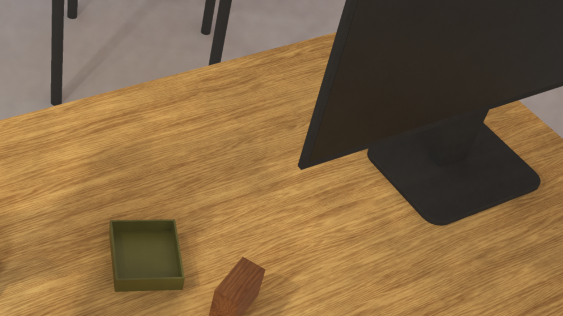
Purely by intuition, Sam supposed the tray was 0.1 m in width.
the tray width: 0.09 m
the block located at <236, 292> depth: 1.03 m
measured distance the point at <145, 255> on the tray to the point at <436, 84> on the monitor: 0.42 m
